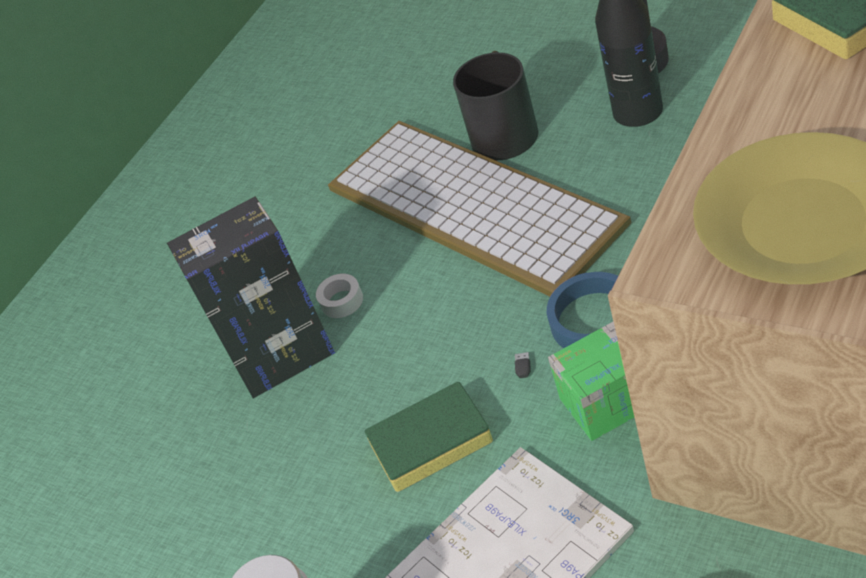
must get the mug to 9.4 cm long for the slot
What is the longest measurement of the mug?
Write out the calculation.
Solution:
Depth ~ 154.8 cm
Edges: (482, 55), (511, 157)
Span in pixels = sqrt((511 - 482)**2 + (157 - 55)**2) = 106 px
Focal length ~ 1310 px
Real span = depth * span in pixels / focal length = 154.8 * 106 / 1310 = 12.5 cm
